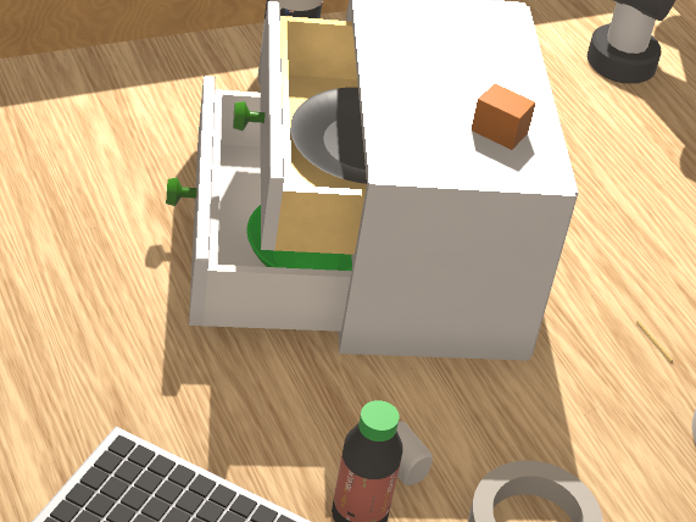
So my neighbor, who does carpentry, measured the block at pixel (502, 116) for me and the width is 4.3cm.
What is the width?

4.3cm

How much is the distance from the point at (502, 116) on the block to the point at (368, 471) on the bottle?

28.5cm

